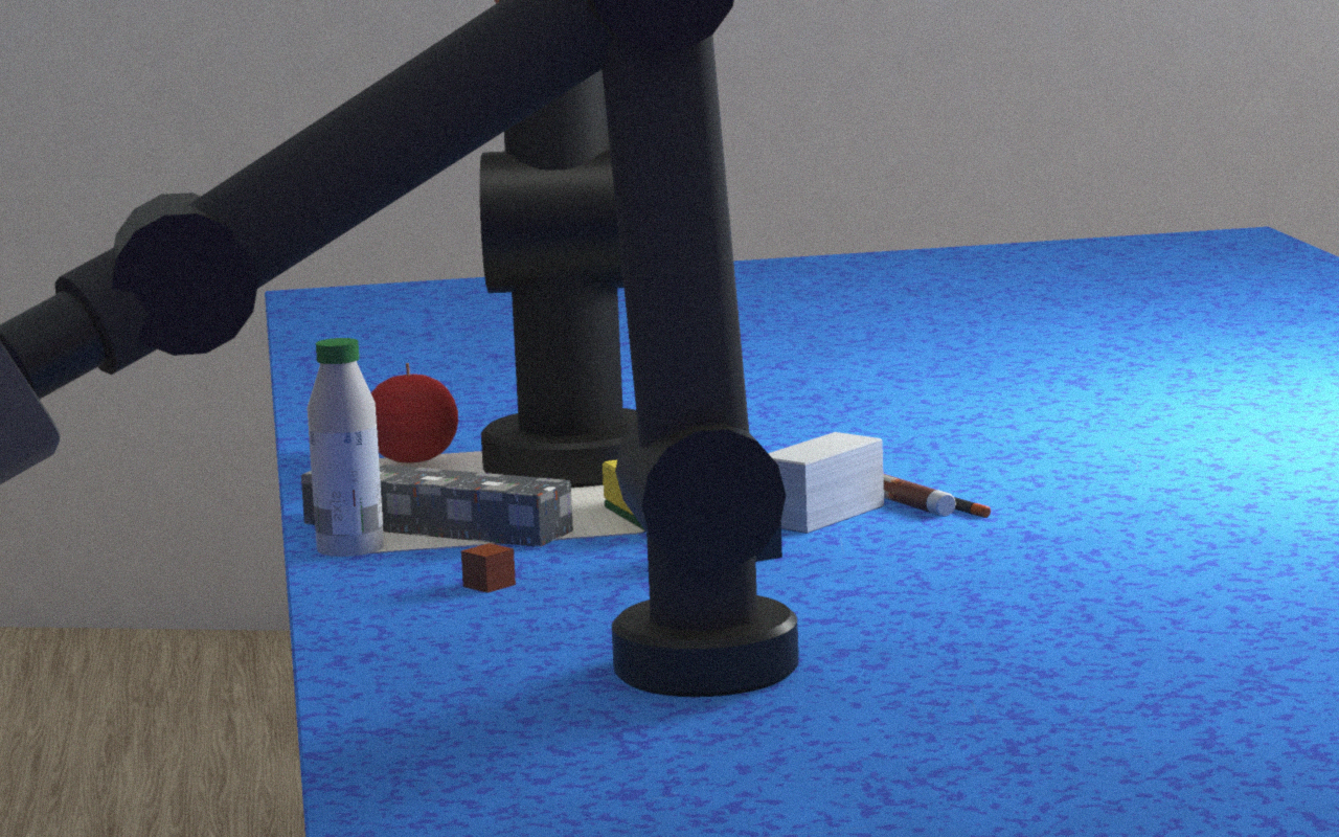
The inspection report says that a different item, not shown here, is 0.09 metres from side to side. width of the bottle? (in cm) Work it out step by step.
Depth ~ 212.1 cm
Opposite edges: (309, 449), (376, 445)
Span in the image = sqrt((376 - 309)**2 + (449 - 445)**2) = 67 px
Focal length ~ 3010 px
Physical span = depth * span in the image / focal length = 212.1 * 67 / 3010 = 4.7 cm
